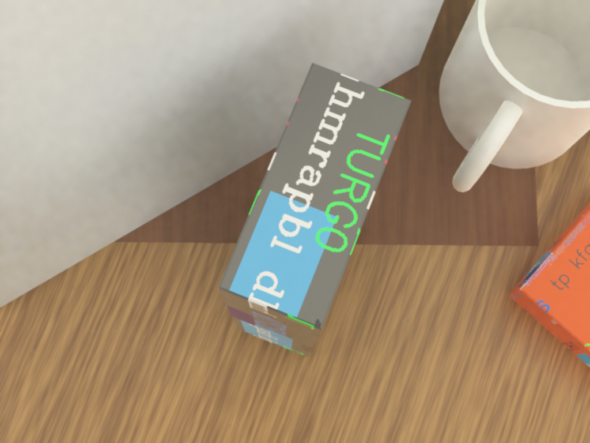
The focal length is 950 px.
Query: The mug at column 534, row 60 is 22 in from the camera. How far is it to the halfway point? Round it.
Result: 11 in
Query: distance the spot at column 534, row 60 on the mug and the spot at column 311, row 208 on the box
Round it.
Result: 10 in
